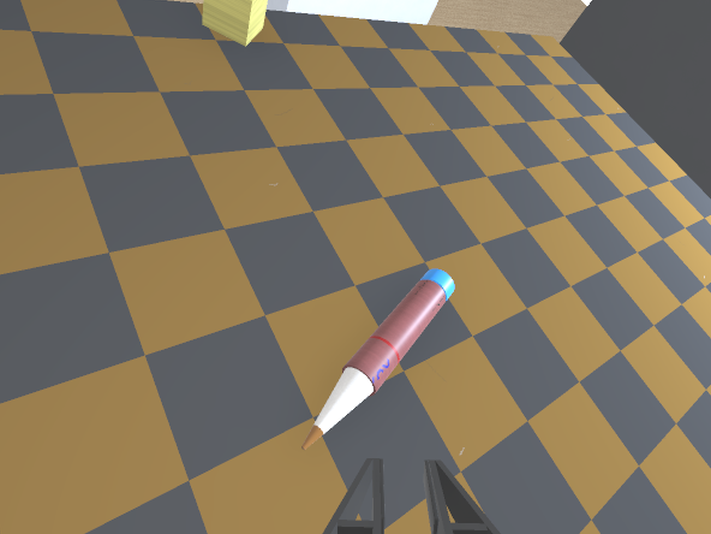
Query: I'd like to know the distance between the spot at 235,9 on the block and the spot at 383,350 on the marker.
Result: They're about 0.244 meters apart.
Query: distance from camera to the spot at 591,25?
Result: Roughly 0.543 meters.
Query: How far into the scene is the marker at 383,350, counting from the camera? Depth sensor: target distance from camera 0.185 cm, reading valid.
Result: 0.185 cm can't be right. It looks like about 0.185 meters.
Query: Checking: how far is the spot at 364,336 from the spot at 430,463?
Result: 0.105 meters or so.
